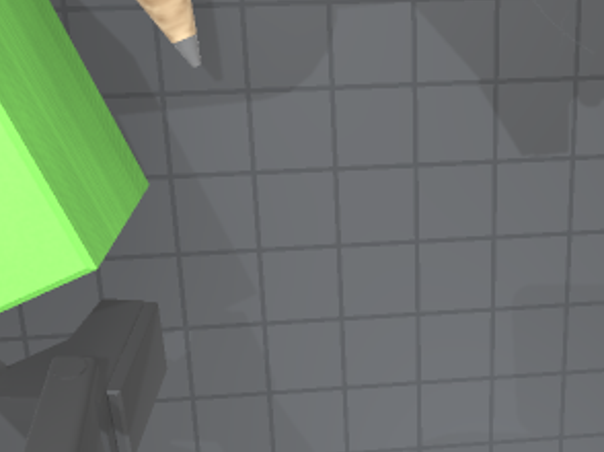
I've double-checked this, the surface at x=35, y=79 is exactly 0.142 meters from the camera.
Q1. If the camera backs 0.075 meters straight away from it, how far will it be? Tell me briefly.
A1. That would be 0.217 meters.

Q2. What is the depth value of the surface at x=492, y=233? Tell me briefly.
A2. The surface at x=492, y=233 is at a depth of 0.183 meters.

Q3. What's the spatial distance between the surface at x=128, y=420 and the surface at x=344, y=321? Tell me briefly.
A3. As the crow flies, the surface at x=128, y=420 to the surface at x=344, y=321 is 0.062 meters.

